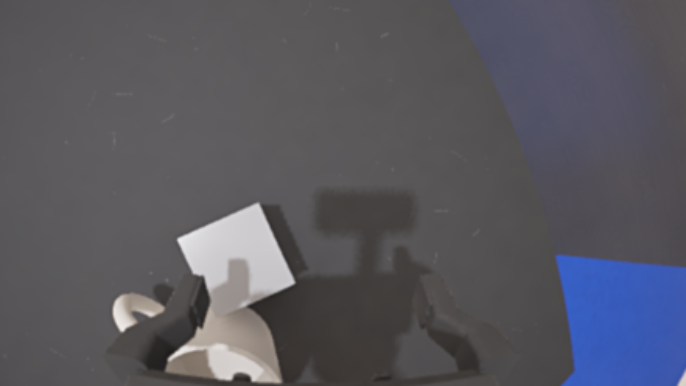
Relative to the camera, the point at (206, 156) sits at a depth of 0.207 m.
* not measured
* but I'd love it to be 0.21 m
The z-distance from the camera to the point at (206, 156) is 0.207 m.
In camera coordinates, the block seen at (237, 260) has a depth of 0.166 m.
